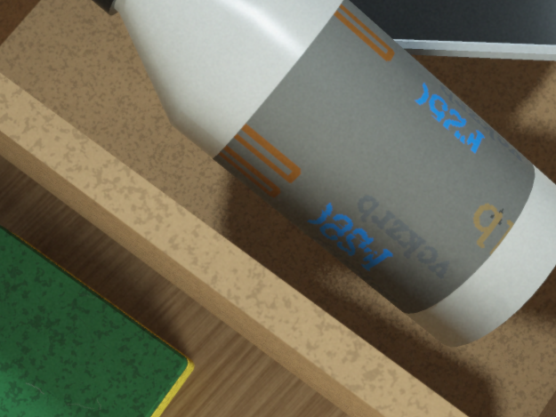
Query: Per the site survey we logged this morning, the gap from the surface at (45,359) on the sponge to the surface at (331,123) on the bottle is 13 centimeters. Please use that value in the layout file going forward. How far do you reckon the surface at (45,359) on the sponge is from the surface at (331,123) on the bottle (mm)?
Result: Straight line: 130 millimetres.
